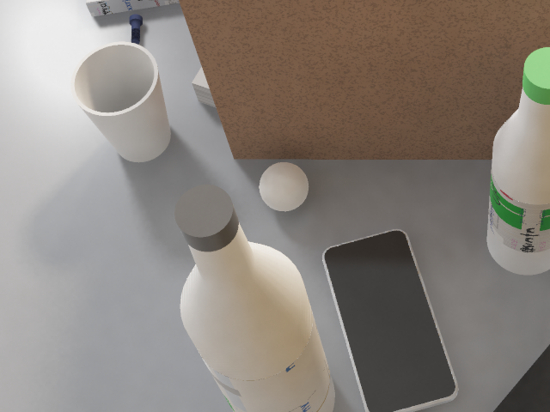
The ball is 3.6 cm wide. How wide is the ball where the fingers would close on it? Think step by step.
Actual span ≈ 3.6 cm (your figure)
Answer: 3.6 cm
